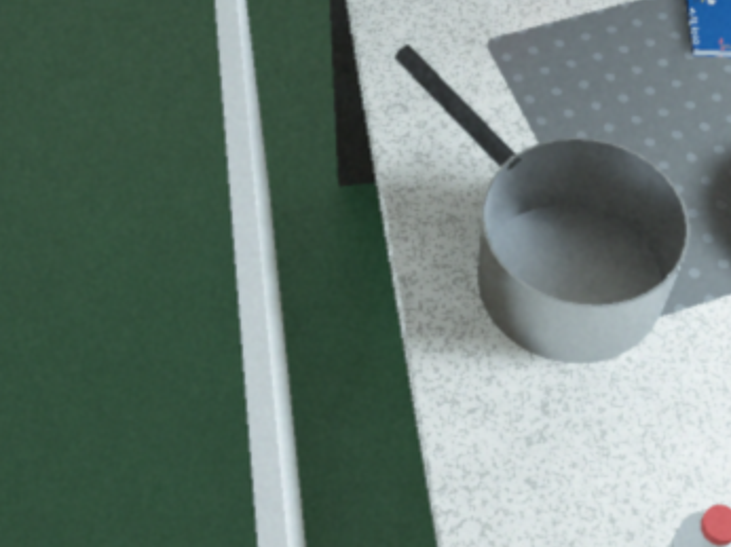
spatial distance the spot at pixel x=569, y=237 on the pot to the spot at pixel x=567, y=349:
0.15 meters
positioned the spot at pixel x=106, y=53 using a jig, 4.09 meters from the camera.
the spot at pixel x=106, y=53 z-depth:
4.09 meters
